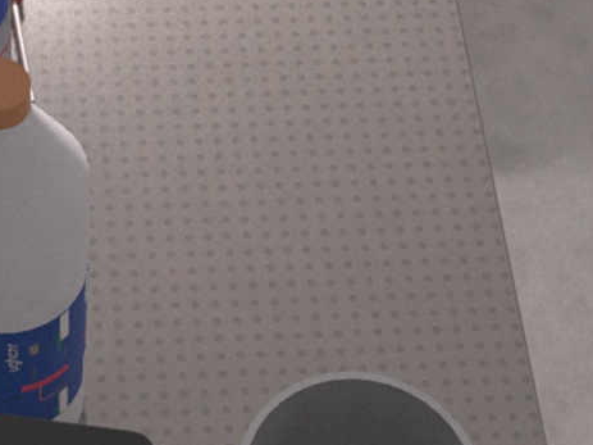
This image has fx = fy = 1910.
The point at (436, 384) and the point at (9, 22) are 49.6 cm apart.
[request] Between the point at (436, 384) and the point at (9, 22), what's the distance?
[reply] 49.6 cm
